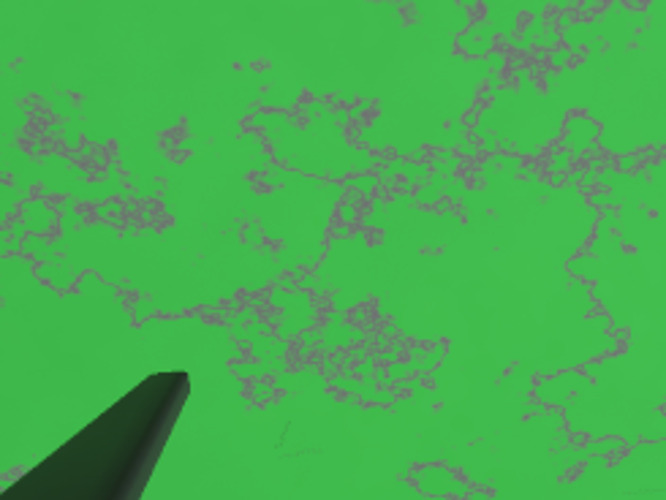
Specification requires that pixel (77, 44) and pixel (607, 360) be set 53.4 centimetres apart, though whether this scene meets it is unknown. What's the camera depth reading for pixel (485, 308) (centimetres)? 22.9
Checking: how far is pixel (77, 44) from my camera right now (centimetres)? 19.3
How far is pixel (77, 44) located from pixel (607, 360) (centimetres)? 12.5
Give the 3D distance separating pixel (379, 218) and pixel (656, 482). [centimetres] 10.5
